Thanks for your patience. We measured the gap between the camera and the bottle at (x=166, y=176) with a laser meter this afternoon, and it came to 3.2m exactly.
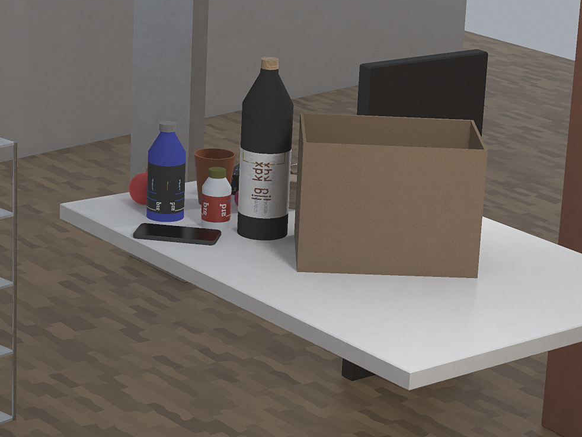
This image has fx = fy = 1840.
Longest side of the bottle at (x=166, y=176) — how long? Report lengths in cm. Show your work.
Depth = 320.0 cm (as stated)
Edges: (165, 222), (167, 121)
Size in the image = √((167 − 165)² + (222 − 121)²) = 101 px
True size = depth × size in the image ÷ focal length = 320.0 × 101 ÷ 1840 = 17.6 cm
